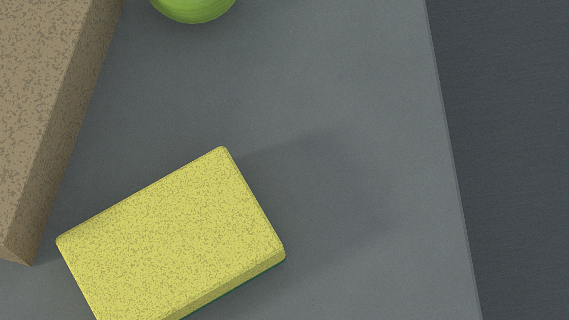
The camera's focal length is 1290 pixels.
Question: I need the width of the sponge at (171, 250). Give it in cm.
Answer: 7.8

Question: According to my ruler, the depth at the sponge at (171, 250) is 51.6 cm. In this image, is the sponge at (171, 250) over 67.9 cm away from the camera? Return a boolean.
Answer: False

